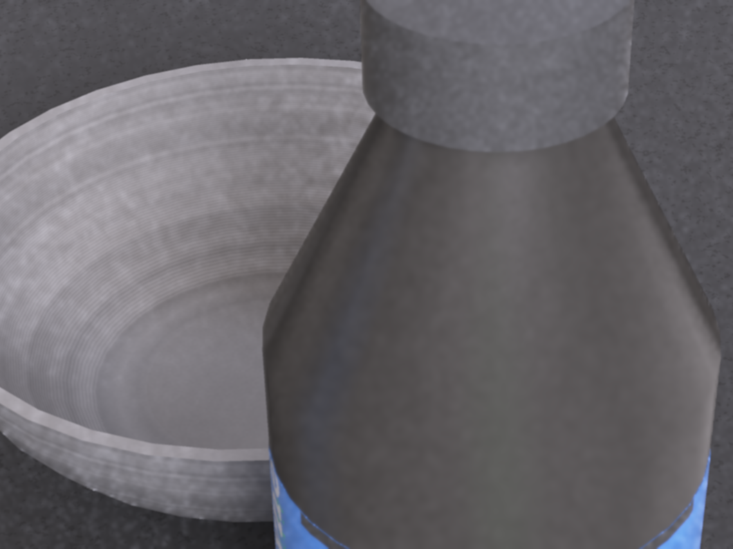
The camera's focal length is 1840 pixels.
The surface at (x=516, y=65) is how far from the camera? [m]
0.19m.
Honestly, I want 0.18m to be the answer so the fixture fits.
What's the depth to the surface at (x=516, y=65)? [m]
0.19m.
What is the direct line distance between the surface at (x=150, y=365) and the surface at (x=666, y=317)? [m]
0.201m.
